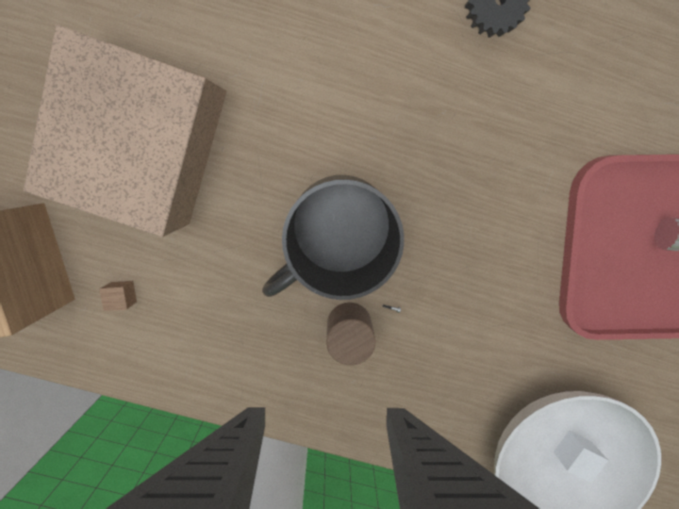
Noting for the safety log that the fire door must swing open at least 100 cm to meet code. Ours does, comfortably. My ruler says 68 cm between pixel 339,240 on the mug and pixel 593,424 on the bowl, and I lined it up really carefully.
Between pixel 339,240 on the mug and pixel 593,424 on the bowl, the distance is 68 cm.
